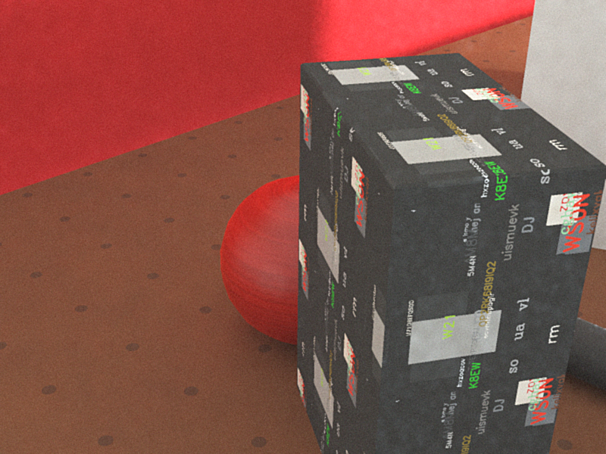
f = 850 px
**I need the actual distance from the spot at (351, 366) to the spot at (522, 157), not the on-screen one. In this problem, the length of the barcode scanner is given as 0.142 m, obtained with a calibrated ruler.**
0.09 m

